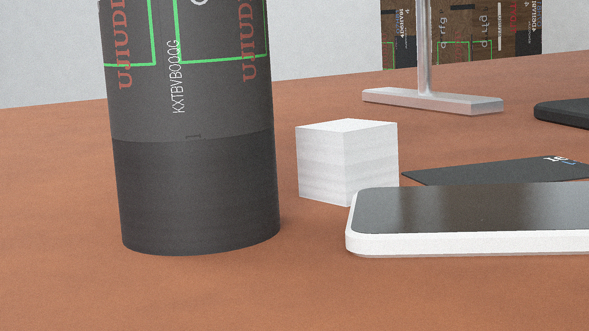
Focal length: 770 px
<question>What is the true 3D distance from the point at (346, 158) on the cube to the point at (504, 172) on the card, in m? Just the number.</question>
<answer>0.093</answer>
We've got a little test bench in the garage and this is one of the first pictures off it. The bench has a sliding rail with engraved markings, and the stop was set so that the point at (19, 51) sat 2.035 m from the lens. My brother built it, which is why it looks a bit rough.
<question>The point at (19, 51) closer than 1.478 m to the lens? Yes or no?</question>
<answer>no</answer>
